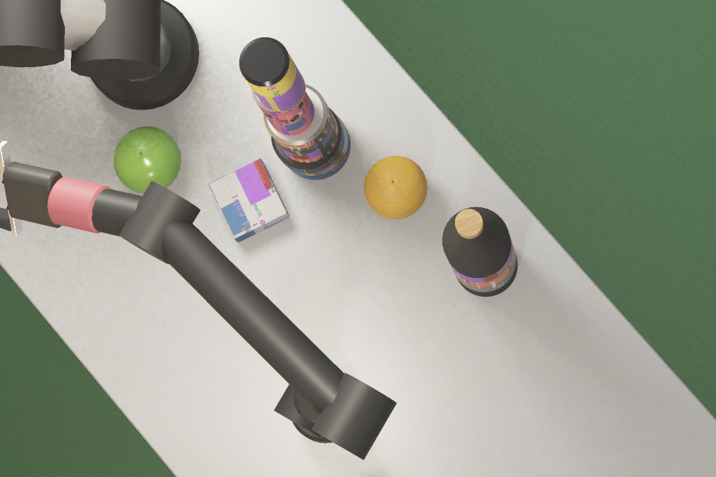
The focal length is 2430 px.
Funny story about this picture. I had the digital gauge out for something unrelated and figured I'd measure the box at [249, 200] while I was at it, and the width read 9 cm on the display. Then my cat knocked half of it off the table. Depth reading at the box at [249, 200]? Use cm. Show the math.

Physical span: about 9.0 cm, as given
Edges: (222, 213), (275, 187)
Span in pixels = sqrt((275 - 222)^2 + (213 - 187)^2) = 59 px
Depth = focal length * physical span / span in pixels = 2430 * 9.0 / 59 = 370.7 cm
